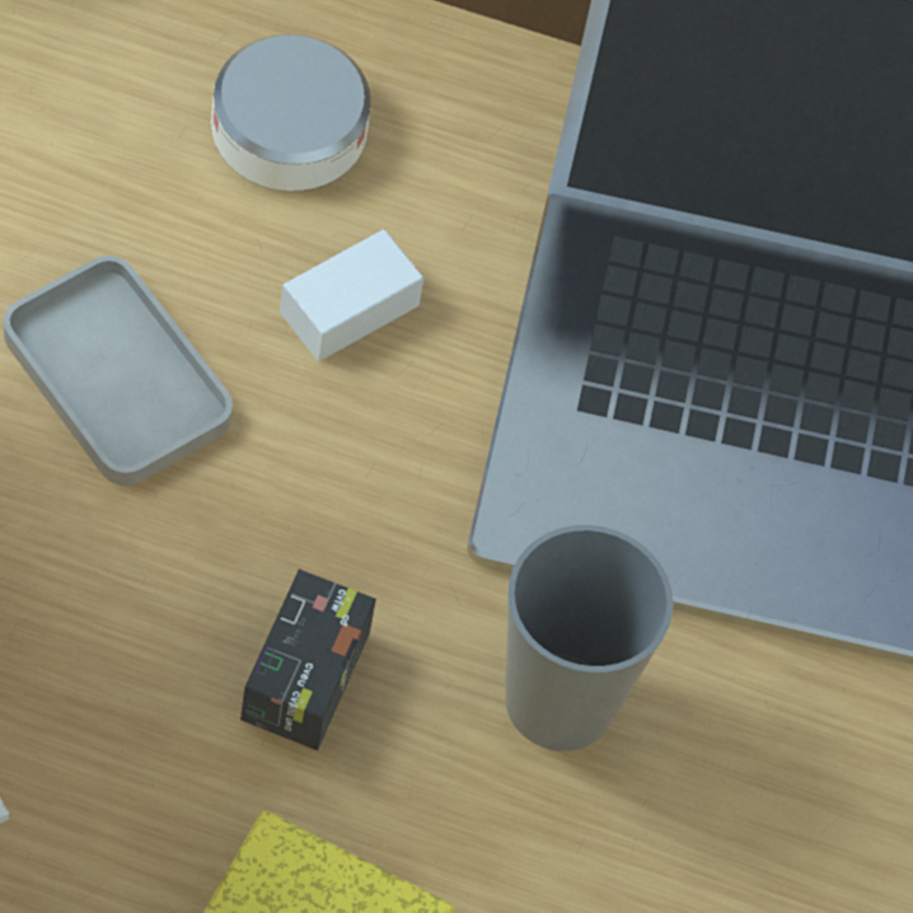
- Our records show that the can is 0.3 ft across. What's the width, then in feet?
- 0.3 ft
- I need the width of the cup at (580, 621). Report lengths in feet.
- 0.3 ft
